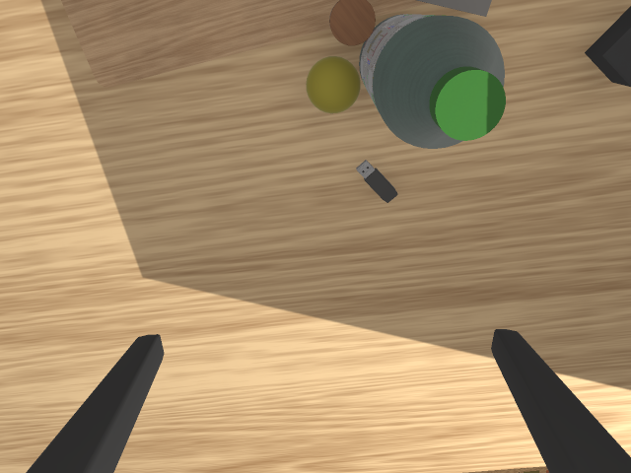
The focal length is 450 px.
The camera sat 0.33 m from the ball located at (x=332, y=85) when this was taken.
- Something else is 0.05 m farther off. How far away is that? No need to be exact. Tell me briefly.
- That would be 0.38 m.
